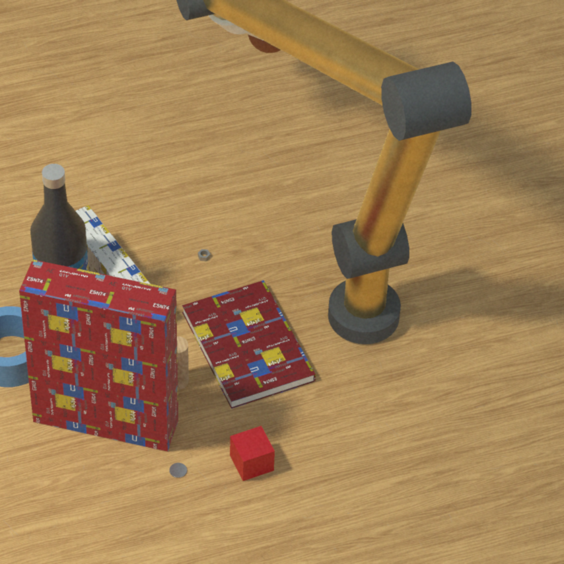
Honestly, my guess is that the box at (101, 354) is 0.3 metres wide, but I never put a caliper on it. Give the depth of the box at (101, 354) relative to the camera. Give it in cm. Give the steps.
True size ≈ 20.4 cm
Edges: (24, 339), (177, 371)
Size in pixels = √((177 − 24)² + (371 − 339)²) = 156 px
Focal length ≈ 2060 px
Depth = focal length × true size / size in pixels = 2060 × 20.4 / 156 = 269.4 cm
